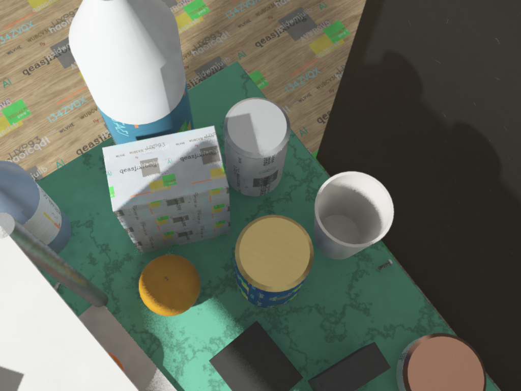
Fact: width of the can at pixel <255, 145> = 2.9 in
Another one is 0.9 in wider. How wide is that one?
Going by the figure you gave, it's 3.8 in.

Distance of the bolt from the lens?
The camera is 31.3 in from the bolt.

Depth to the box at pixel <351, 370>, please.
The depth is 26.4 in.

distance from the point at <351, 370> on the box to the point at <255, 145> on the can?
Straight line: 10.8 in.

